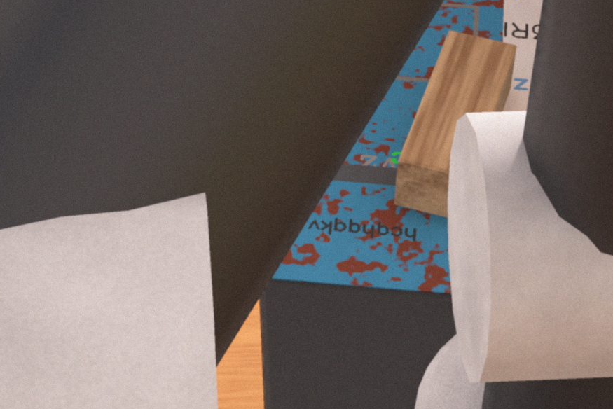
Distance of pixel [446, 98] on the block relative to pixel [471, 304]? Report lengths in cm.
24.5 centimetres
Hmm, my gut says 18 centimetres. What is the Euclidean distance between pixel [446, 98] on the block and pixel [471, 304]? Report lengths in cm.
24.5 centimetres
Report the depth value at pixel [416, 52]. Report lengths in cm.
109.1 centimetres
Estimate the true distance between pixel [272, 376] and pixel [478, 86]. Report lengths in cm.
19.3 centimetres
